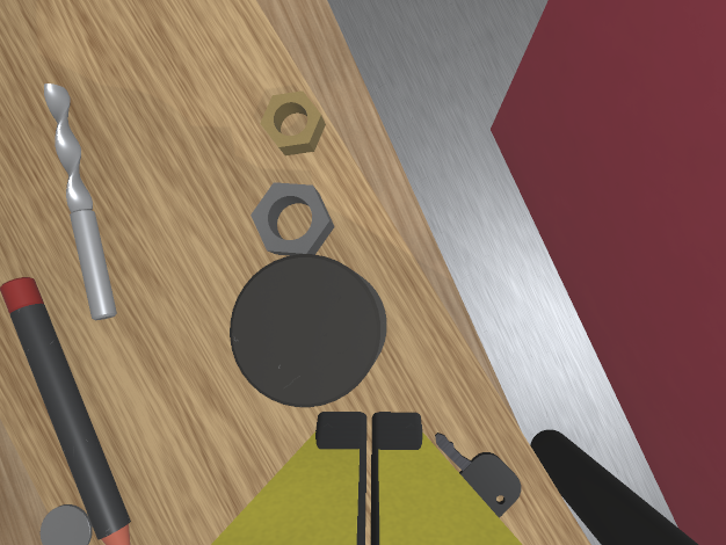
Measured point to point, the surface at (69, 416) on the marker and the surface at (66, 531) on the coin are 5.8 cm apart.
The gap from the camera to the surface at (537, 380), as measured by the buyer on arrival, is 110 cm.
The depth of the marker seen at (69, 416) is 23.7 cm.
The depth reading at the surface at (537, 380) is 110 cm.
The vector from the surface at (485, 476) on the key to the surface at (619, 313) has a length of 75.8 cm.
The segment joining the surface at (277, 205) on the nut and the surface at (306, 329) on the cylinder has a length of 7.6 cm.
